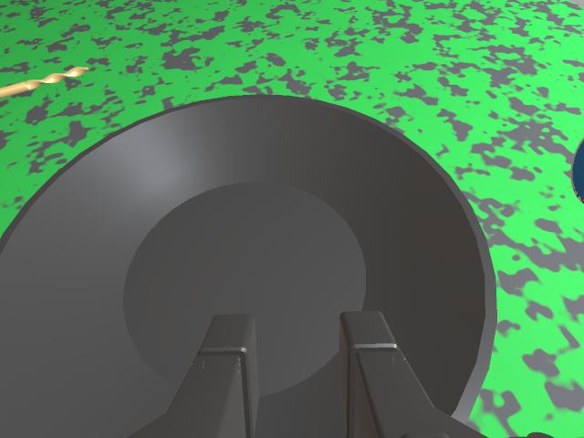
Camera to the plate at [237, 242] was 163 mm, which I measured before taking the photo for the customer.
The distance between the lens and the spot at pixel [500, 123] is 214 mm.
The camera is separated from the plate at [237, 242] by 163 mm.
